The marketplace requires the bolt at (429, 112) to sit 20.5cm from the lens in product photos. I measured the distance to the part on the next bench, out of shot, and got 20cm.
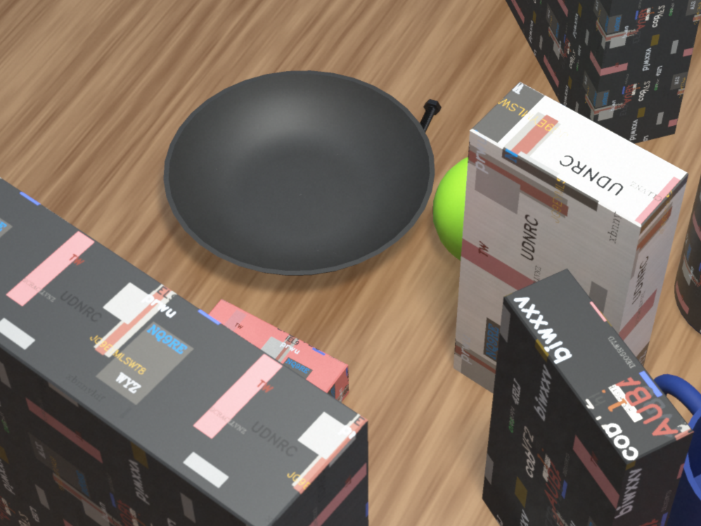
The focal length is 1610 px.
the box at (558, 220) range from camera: 73.1cm.
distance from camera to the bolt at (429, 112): 99.2cm.
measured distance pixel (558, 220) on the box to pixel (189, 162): 29.5cm.
